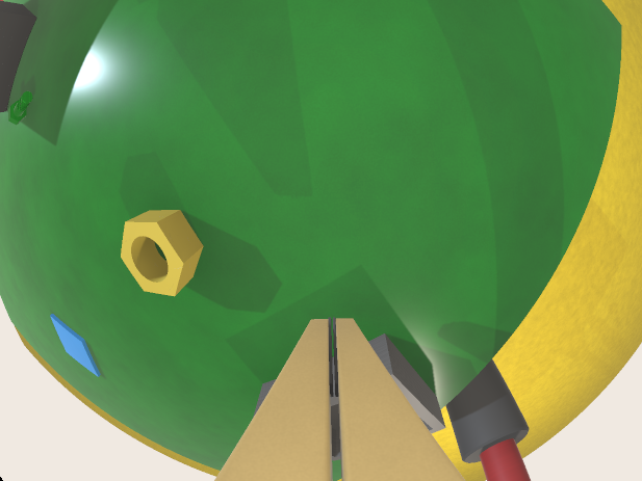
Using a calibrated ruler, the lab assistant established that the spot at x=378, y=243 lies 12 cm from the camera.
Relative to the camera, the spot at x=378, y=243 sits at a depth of 12 cm.
